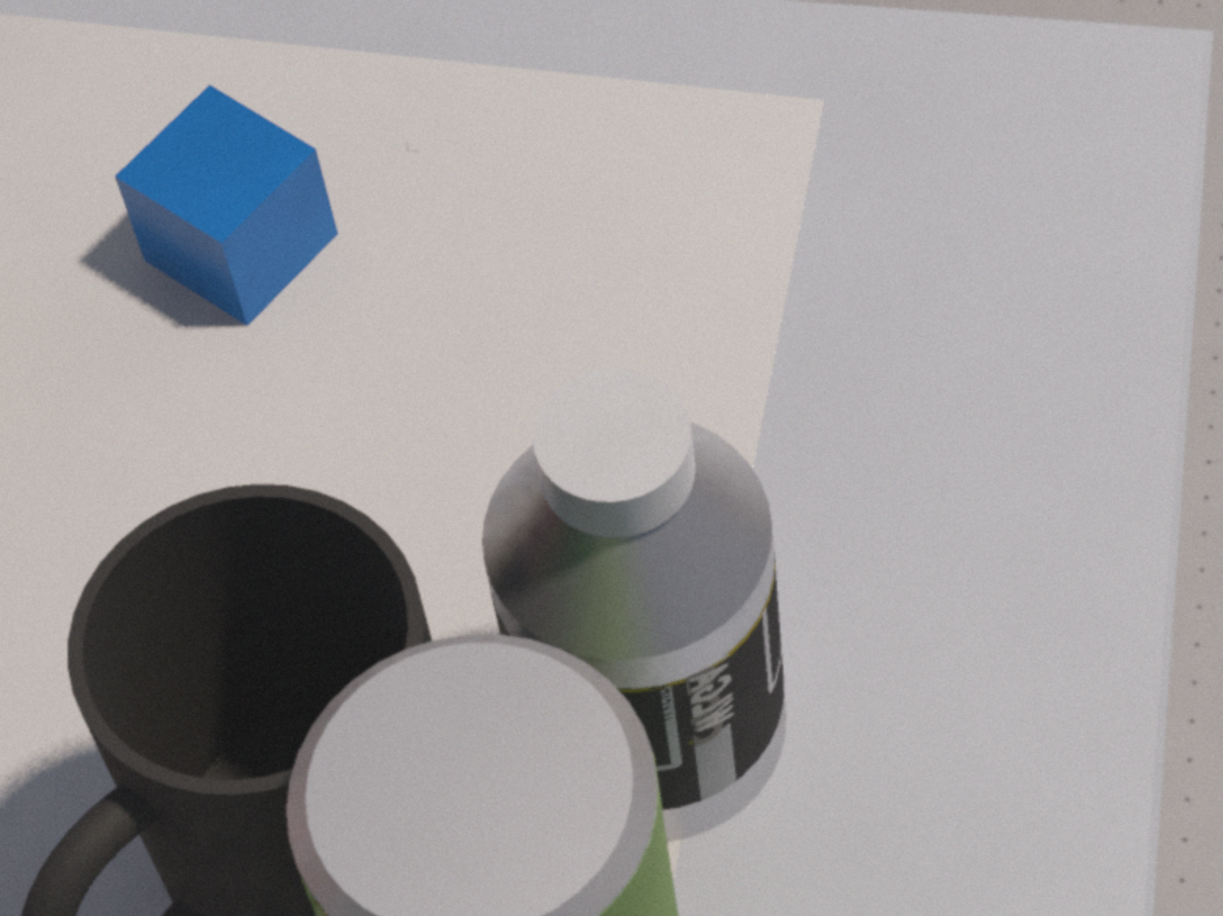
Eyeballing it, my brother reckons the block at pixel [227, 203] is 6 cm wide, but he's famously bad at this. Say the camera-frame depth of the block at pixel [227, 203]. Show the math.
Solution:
Physical size: about 4.6 cm
Edge pixels: (158, 135), (299, 273)
Apparent size = sqrt((299 - 158)^2 + (273 - 135)^2) = 197 px
Focal length: about 3190 px
Distance from the camera = focal length * physical size / apparent size = 3190 * 4.6 / 197 = 74.5 cm
